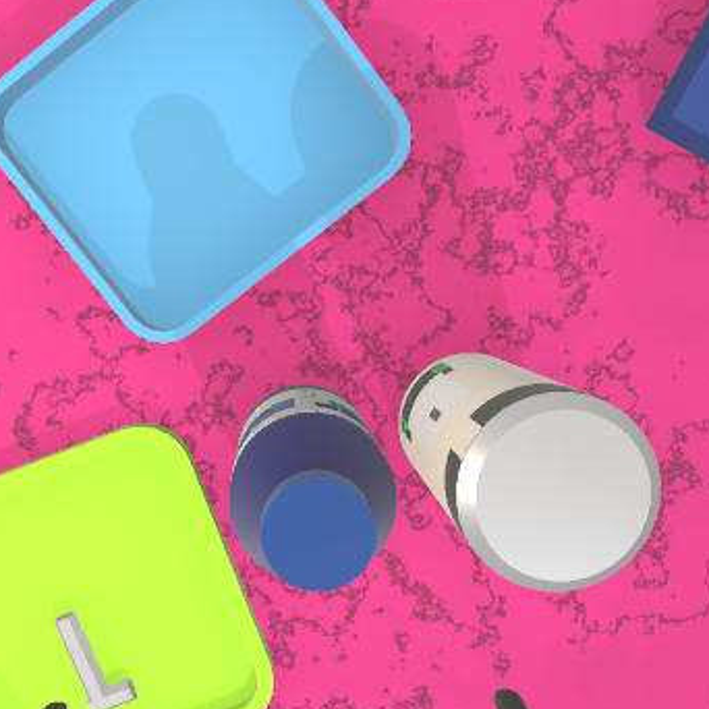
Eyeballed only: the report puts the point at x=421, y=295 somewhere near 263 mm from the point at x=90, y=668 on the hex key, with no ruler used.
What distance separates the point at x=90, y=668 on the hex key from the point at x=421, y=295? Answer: about 192 mm
